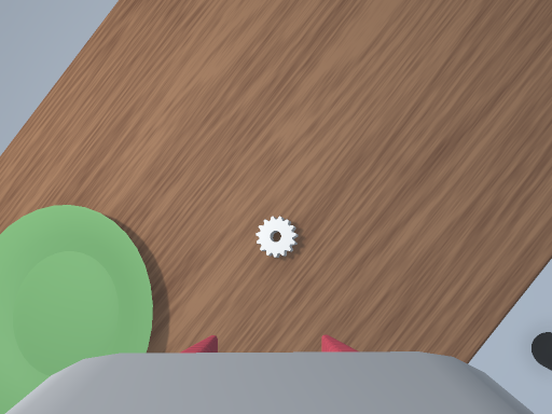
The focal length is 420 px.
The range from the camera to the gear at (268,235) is 42 cm.
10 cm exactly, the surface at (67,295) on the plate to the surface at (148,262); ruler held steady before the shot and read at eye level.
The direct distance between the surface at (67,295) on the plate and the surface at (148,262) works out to 10 cm.
